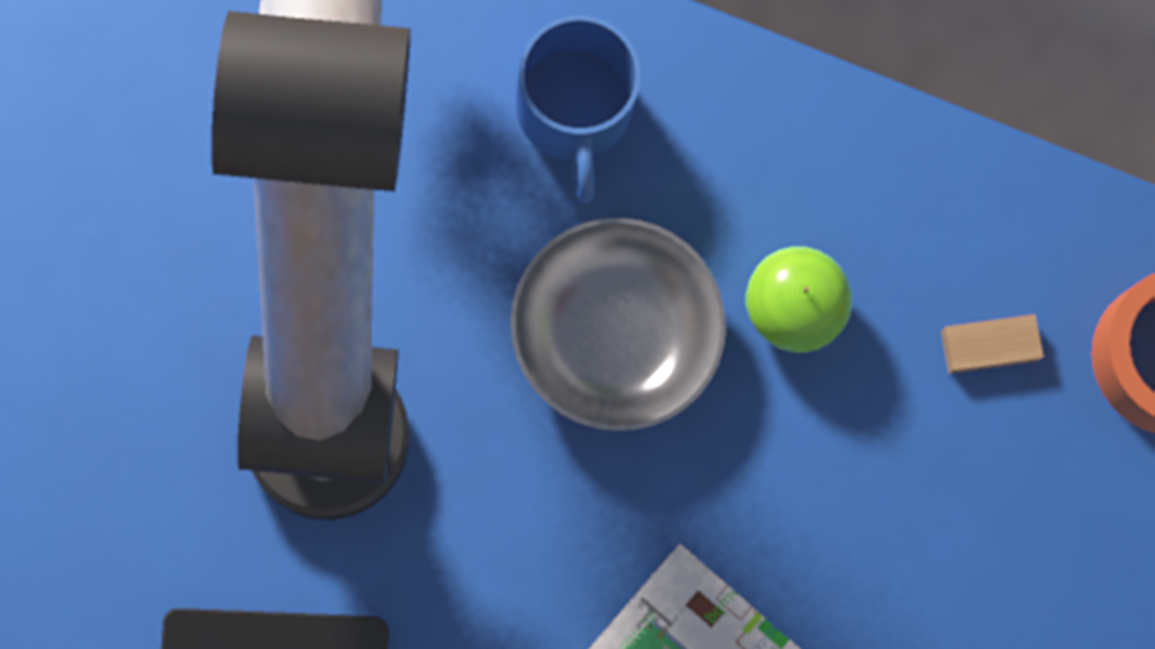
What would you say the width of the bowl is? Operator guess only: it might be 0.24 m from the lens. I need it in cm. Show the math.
Distance ≈ 177.1 cm
Edges: (511, 324), (725, 324)
Apparent span = 725 − 511 = 214 px
Focal length ≈ 2810 px
Actual span = distance × apparent span / focal length = 177.1 × 214 / 2810 = 13.5 cm
